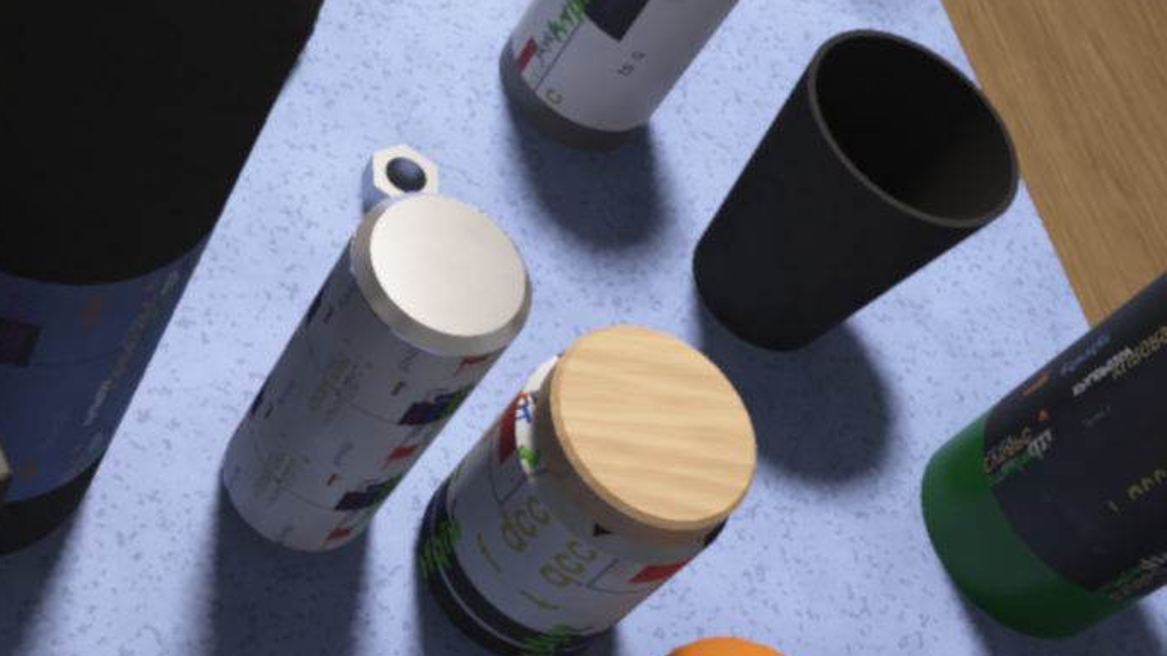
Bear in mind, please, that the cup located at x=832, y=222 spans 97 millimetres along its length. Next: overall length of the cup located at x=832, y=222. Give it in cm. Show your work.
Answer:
True span ≈ 9.7 cm (as stated)
So the length is 9.7 cm.
